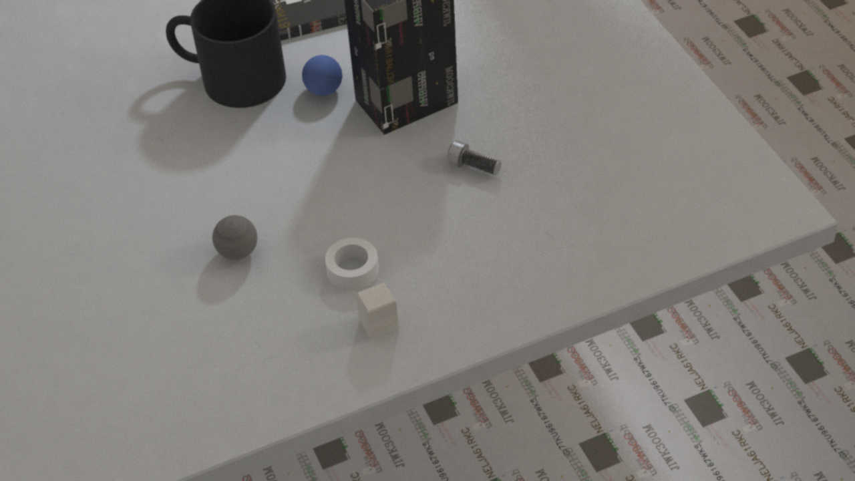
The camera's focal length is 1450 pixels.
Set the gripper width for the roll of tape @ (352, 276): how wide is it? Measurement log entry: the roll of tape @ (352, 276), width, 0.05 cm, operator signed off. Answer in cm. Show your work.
0.05 cm can't be right, so I'll go by the picture.
Distance from the camera ≈ 135.8 cm
Edge pixels: (326, 267), (377, 260)
Size in pixels = sqrt((377 - 326)^2 + (267 - 260)^2) = 51 px
True size = distance from the camera * size in pixels / focal length = 135.8 * 51 / 1450 = 4.8 cm
